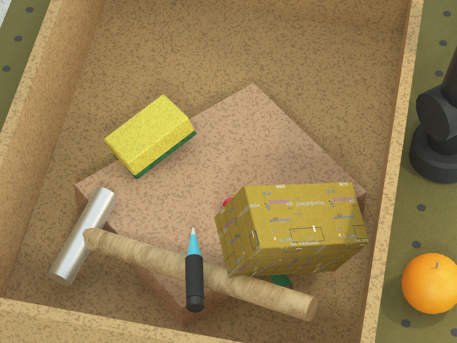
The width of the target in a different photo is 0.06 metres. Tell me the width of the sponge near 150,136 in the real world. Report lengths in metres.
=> 0.06
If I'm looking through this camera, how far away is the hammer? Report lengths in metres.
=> 1.38
